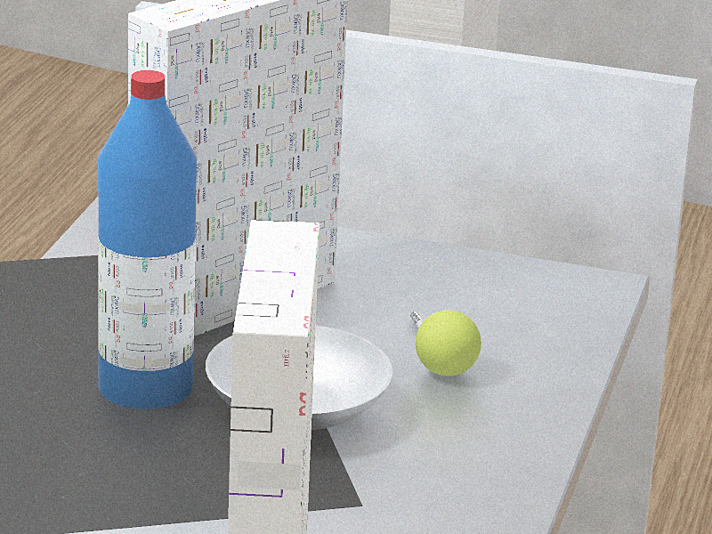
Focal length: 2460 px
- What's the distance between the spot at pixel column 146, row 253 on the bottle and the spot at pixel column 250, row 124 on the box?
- 0.2 m
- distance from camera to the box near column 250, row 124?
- 2.3 m
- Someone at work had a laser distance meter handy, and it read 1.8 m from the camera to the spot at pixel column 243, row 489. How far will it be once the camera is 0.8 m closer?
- 1 m
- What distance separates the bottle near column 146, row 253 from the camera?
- 2.2 m
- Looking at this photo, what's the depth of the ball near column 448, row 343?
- 2.3 m
